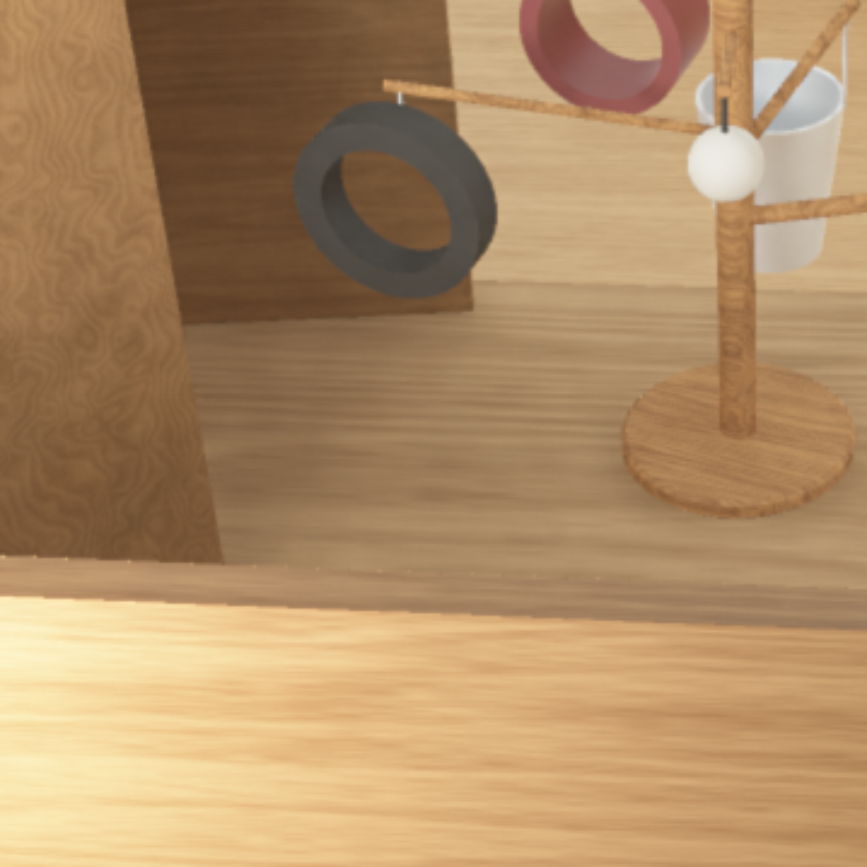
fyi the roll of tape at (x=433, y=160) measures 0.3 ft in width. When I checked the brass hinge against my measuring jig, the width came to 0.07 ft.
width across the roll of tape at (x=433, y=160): 0.3 ft.
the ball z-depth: 3.4 ft.
